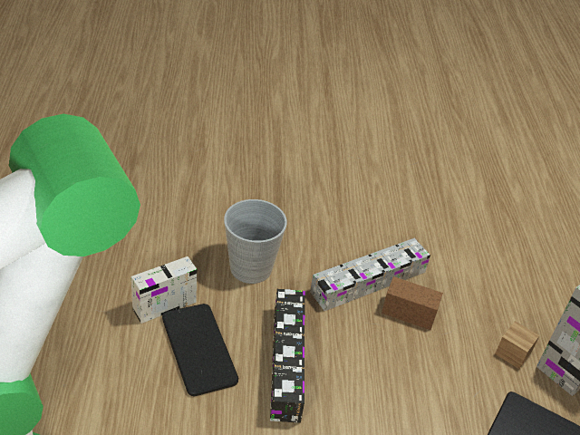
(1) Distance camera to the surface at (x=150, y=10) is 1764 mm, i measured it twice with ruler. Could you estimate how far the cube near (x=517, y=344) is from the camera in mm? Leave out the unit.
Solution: 1107
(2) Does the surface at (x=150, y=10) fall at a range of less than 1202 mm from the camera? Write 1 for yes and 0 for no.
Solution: 0
